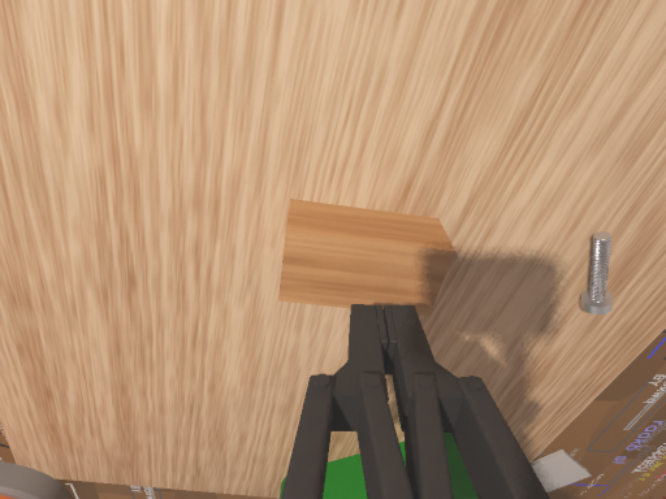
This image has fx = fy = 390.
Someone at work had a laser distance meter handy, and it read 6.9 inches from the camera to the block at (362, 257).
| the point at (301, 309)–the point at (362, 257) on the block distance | 2.9 inches |
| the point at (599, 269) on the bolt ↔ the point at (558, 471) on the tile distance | 9.2 inches |
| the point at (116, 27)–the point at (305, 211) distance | 4 inches |
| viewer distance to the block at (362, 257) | 6.9 inches |
